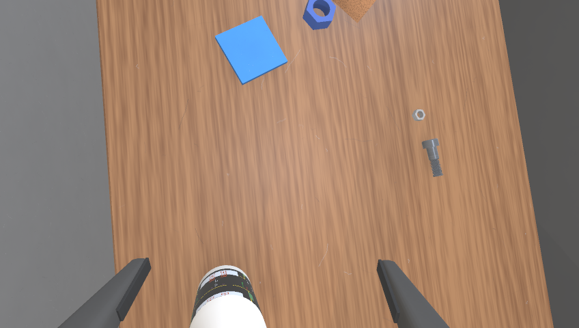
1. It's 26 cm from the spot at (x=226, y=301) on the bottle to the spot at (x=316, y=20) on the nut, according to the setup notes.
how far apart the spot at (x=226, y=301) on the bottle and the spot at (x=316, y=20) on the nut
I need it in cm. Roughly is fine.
26 cm
